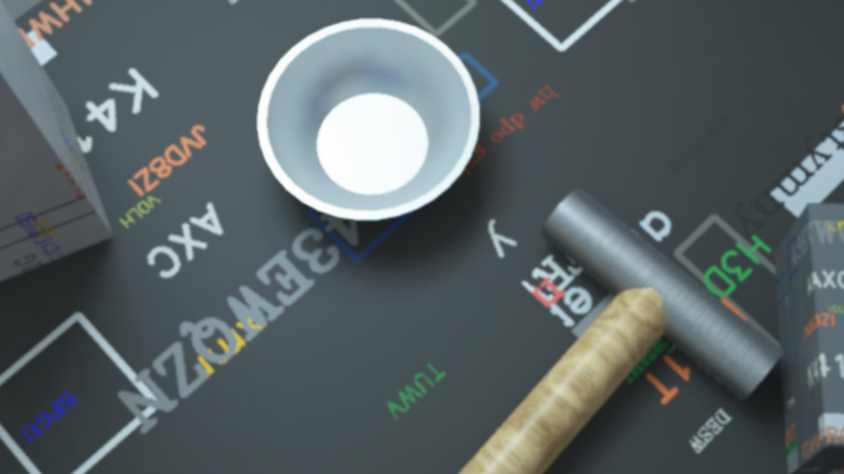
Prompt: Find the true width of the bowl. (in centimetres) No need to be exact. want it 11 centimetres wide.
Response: 9 centimetres

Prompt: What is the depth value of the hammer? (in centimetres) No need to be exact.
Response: 53 centimetres

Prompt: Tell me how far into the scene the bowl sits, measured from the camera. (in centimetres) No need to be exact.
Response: 60 centimetres

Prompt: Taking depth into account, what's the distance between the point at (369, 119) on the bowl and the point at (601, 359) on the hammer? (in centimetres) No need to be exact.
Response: 16 centimetres

